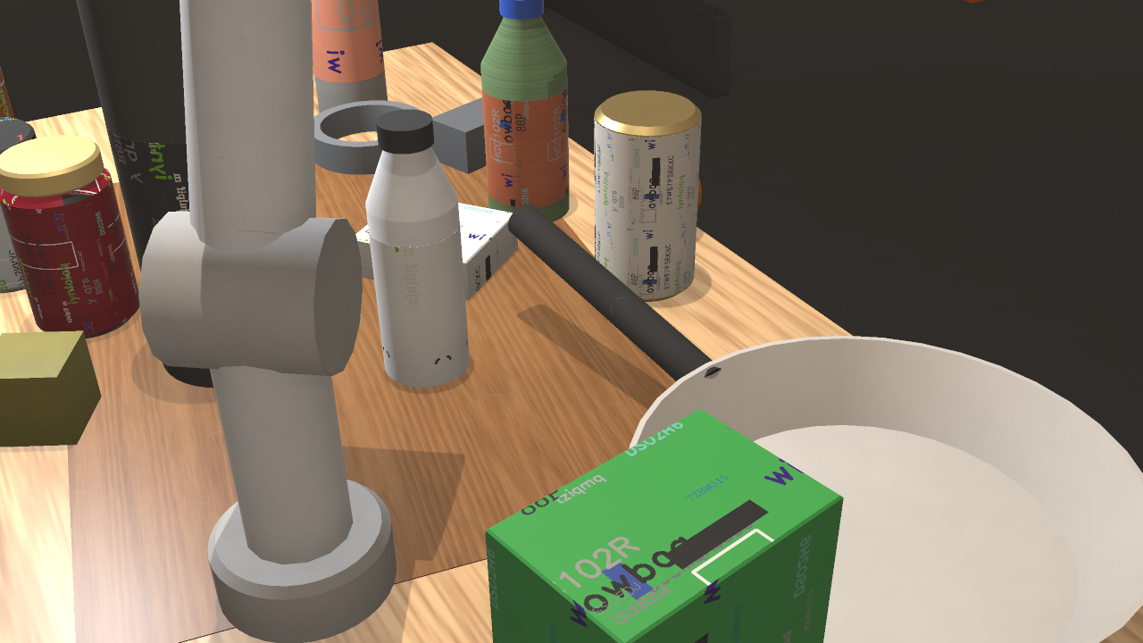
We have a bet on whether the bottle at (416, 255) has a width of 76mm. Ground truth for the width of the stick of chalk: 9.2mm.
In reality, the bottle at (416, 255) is 50mm wide.
